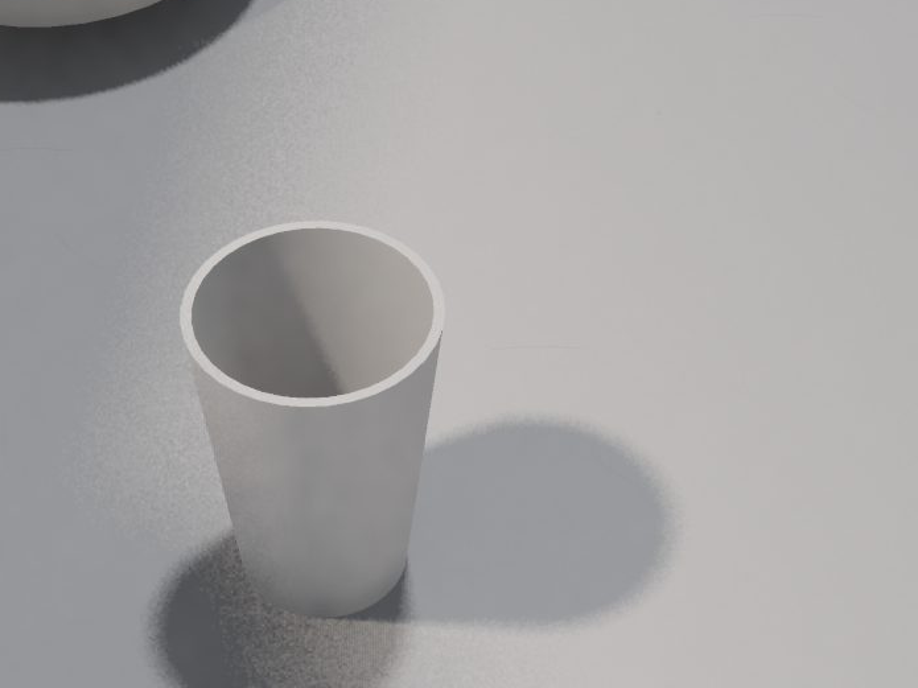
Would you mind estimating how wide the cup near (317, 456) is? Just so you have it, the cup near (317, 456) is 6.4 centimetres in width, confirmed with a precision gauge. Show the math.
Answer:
True size = 6.4 cm (from the question)
Answer: 6.4 cm
